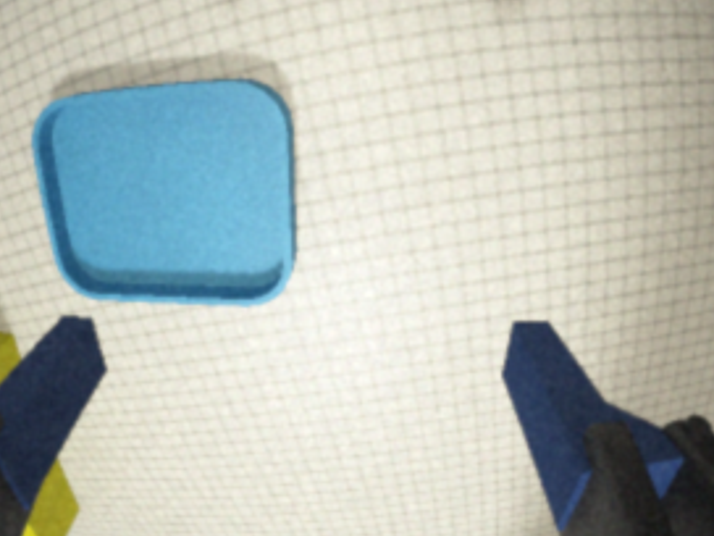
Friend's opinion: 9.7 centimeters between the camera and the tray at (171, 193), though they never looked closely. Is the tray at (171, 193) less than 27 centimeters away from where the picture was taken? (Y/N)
Y
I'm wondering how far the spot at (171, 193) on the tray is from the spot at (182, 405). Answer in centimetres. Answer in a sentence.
Measured point to point, the spot at (171, 193) on the tray and the spot at (182, 405) are 11.4 centimeters apart.
